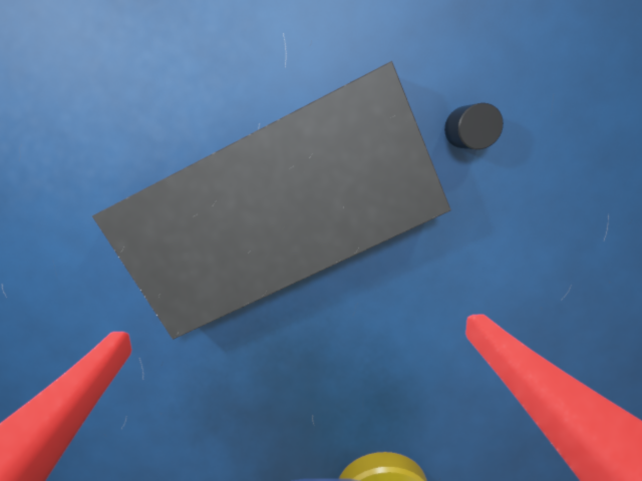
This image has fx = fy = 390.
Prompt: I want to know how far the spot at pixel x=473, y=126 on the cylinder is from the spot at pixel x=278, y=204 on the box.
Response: Straight line: 145 millimeters.

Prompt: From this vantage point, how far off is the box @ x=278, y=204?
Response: It's about 267 millimeters away.

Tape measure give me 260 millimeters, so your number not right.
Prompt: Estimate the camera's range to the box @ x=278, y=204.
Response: 260 millimeters.

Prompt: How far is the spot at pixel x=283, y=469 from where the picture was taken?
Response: 366 millimeters.

